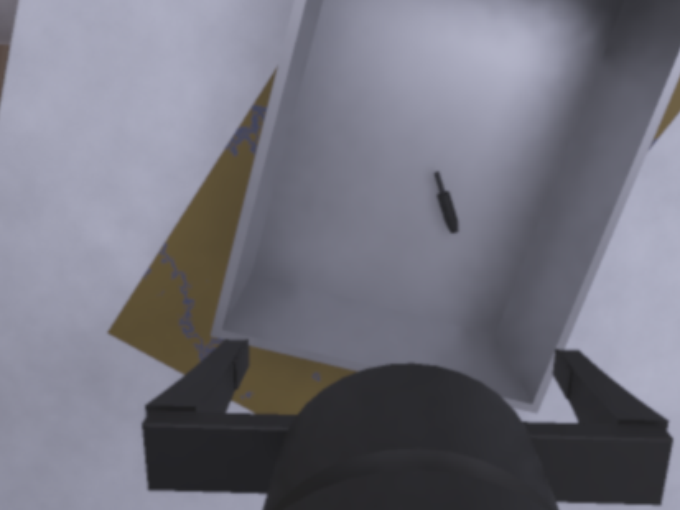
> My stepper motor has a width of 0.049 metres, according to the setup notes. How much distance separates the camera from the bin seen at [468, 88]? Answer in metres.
0.282
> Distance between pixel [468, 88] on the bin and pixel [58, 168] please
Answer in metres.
0.243
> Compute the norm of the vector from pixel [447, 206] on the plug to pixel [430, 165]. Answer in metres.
0.027
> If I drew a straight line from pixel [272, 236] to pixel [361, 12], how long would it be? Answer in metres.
0.14
